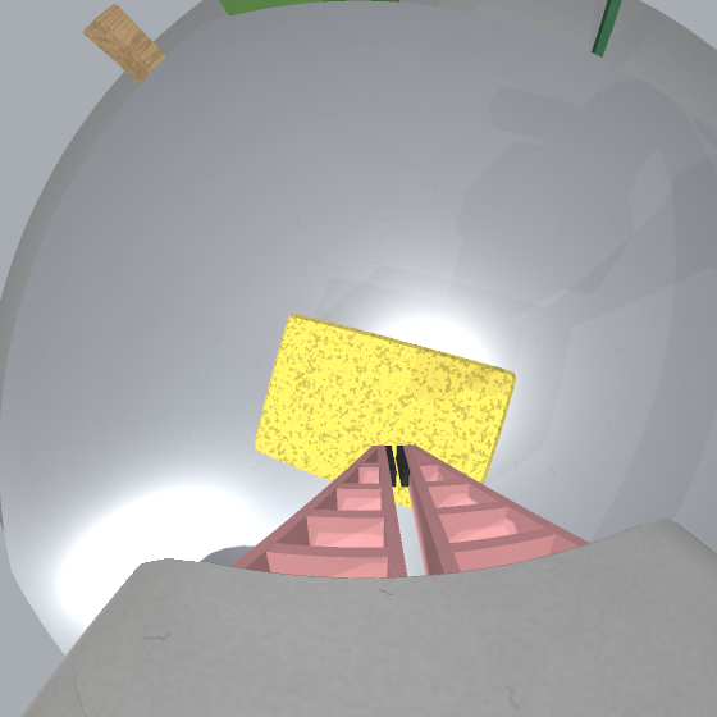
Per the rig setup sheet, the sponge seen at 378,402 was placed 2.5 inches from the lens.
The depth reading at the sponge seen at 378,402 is 2.5 inches.
